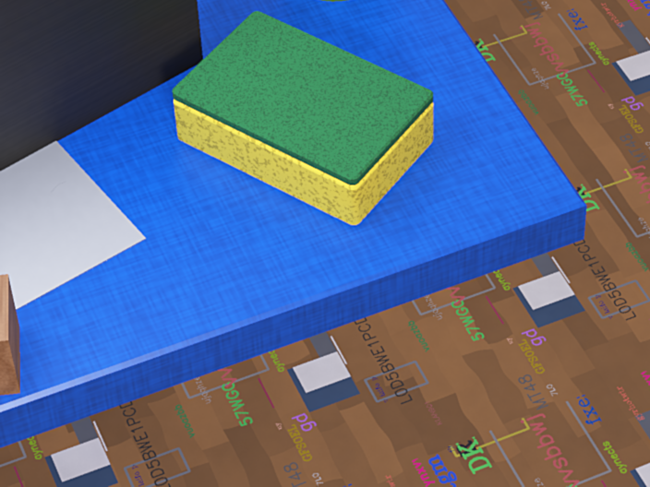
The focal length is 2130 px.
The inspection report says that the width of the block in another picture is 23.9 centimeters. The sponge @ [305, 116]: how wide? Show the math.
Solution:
Distance ≈ 104.7 cm
Endpoints: (268, 184), (336, 47)
Apparent size = √((336 − 268)² + (184 − 47)²) = 153 px
Physical size = distance × apparent size / focal length = 104.7 × 153 / 2130 = 7.5 cm
